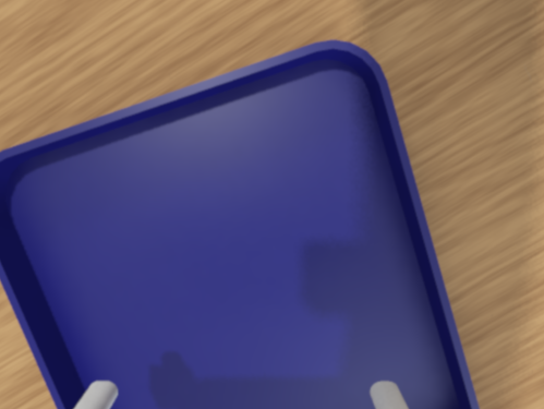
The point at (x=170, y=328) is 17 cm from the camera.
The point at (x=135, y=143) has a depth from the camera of 16 cm.
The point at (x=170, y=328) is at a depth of 17 cm.
